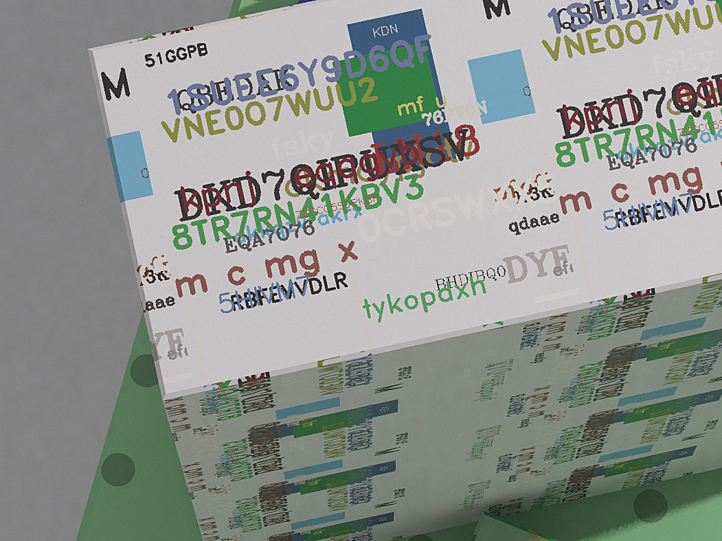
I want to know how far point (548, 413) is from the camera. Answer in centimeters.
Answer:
approximately 74.4 cm
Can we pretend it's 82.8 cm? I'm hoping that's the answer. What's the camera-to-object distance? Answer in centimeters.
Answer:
approximately 74.4 cm
